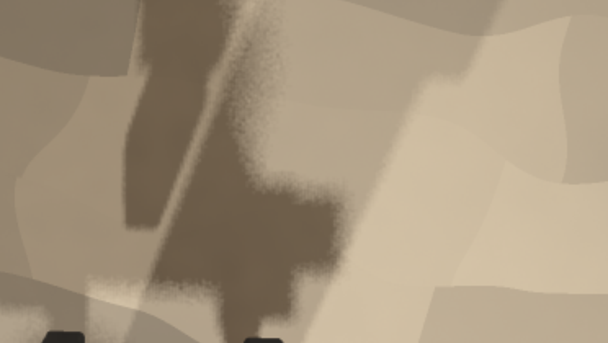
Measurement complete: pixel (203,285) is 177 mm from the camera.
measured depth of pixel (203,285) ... 177 mm.
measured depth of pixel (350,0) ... 173 mm.
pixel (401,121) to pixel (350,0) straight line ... 33 mm.
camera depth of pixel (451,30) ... 178 mm.
